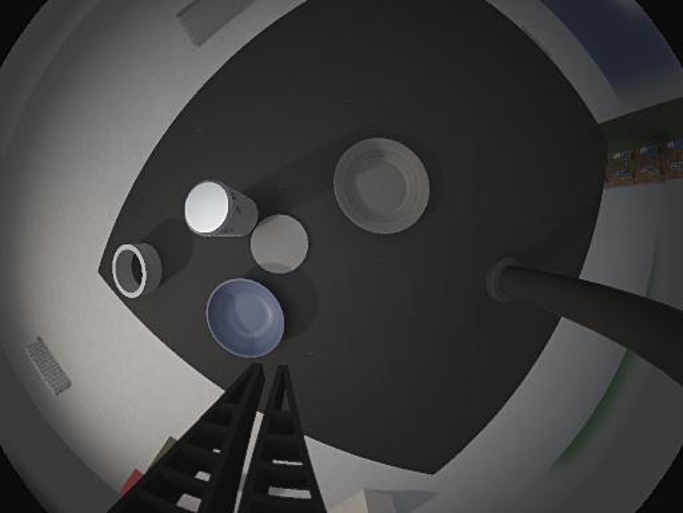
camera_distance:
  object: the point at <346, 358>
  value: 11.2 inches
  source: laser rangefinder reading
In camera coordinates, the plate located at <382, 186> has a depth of 10.6 inches.
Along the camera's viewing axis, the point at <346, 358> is 11.2 inches out.
